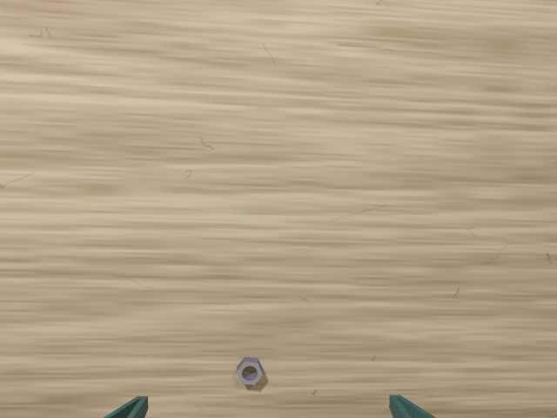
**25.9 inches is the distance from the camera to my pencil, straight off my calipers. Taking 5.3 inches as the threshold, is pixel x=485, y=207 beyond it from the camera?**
yes

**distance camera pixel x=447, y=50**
approximately 7.4 inches

